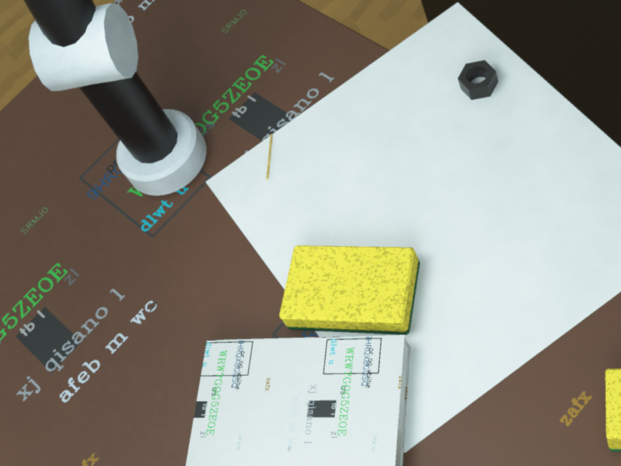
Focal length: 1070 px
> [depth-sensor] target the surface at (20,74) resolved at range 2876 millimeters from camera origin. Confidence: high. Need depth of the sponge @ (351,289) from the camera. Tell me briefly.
Depth: 1156 millimeters.
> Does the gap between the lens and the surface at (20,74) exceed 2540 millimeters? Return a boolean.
true
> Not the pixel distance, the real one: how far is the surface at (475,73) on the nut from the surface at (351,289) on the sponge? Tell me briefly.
It comes to 322 millimeters.
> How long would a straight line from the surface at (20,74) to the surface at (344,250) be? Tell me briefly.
1930 millimeters
